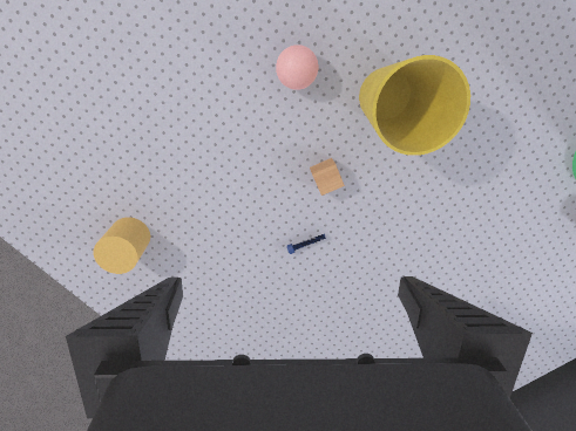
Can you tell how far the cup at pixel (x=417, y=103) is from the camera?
39 centimetres

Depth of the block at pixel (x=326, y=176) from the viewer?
41.1 centimetres

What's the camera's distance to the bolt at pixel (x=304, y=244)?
46.7 centimetres

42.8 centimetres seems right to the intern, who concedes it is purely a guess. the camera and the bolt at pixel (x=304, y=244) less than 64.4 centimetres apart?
Yes

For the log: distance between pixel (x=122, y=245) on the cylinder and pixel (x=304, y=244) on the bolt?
21.3 centimetres

